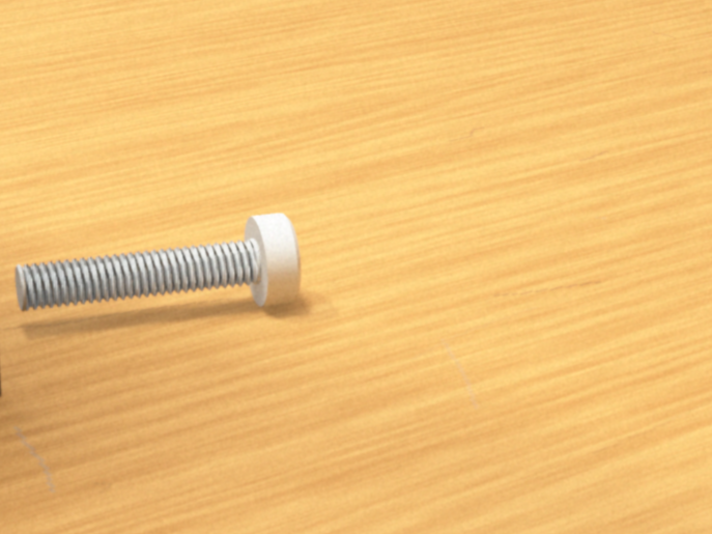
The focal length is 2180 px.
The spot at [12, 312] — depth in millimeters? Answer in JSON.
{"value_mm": 365}
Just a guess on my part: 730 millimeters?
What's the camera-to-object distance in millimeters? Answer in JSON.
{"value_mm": 365}
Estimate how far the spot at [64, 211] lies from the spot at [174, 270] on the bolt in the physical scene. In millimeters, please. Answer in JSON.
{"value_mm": 61}
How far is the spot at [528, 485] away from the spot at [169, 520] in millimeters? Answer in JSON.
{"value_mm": 50}
